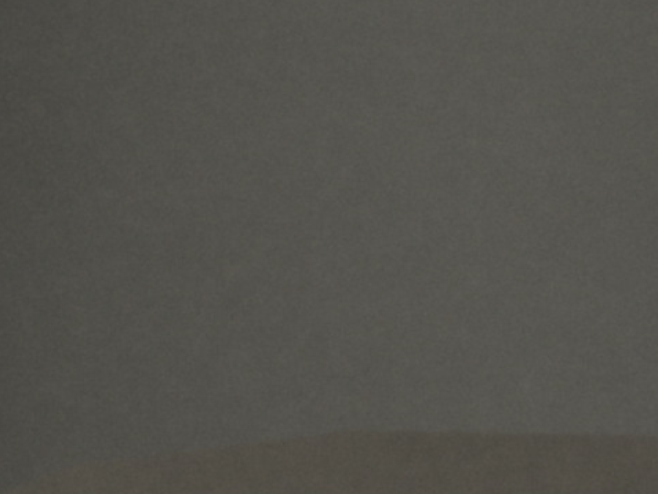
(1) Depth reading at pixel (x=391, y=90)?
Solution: 0.183 m
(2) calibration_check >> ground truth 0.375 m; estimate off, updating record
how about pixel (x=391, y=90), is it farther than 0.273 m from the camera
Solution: Yes
